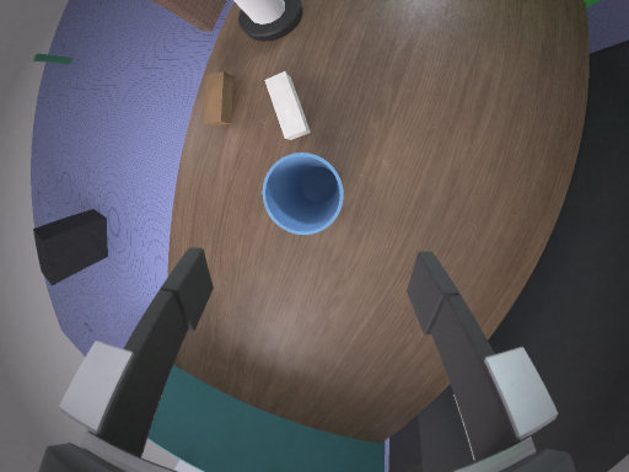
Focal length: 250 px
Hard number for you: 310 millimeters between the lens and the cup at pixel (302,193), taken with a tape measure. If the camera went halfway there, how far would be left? 155 millimeters.
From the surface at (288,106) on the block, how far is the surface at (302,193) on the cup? Around 111 millimeters.
